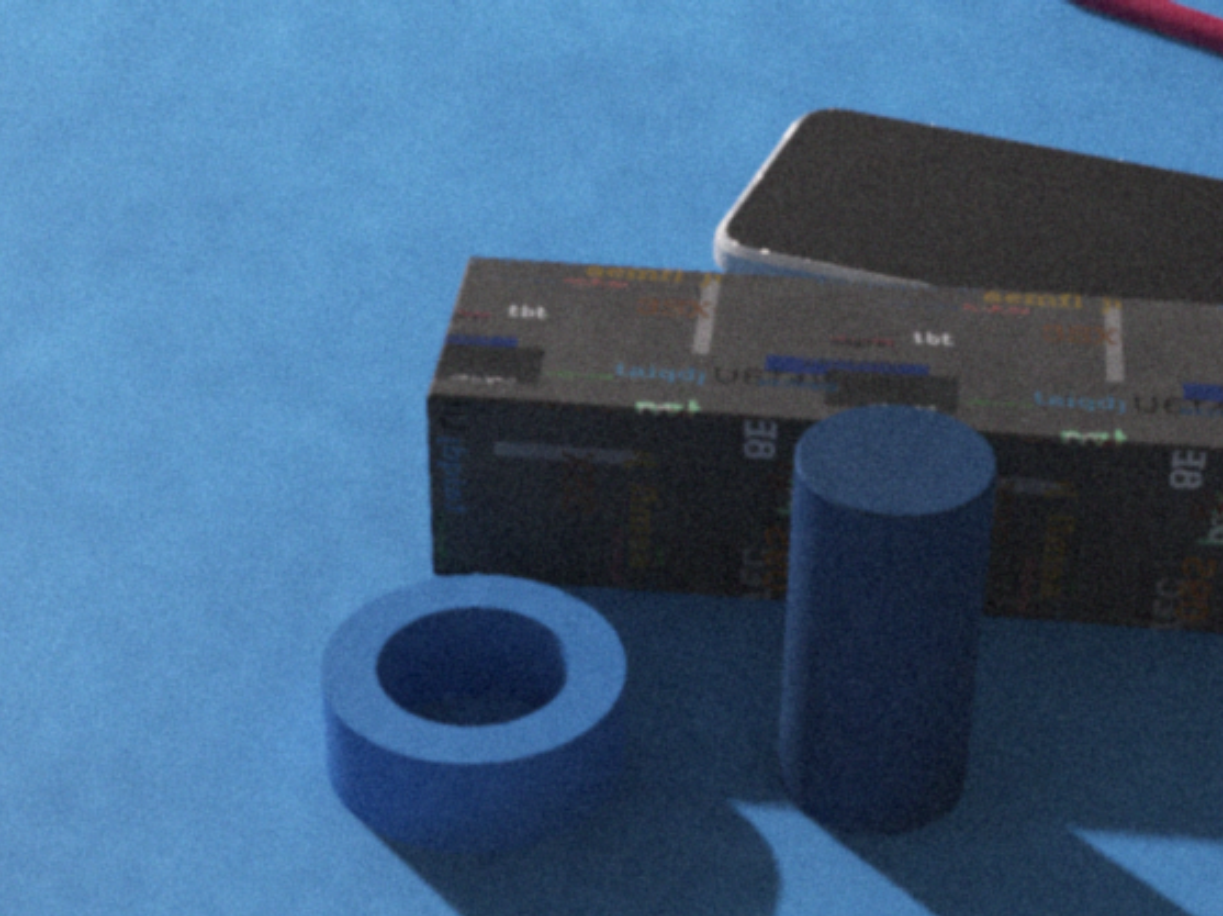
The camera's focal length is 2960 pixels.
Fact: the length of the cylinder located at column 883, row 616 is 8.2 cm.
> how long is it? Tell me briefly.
According to the information above, 8.2 cm.
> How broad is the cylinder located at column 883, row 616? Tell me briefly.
3.6 cm wide.
